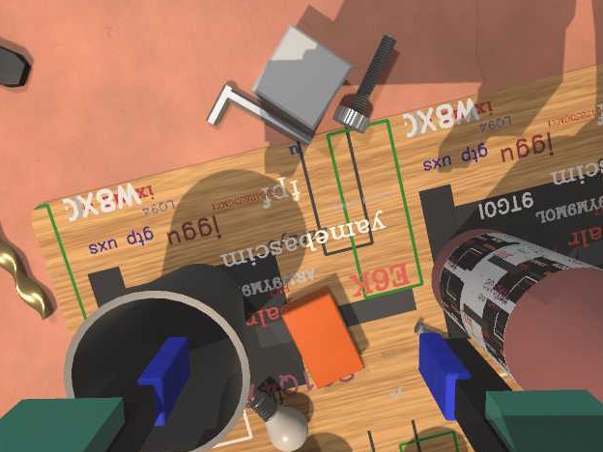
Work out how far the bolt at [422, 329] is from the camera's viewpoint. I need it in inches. Roughly 10.8 in
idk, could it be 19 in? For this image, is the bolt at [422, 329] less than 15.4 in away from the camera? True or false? True
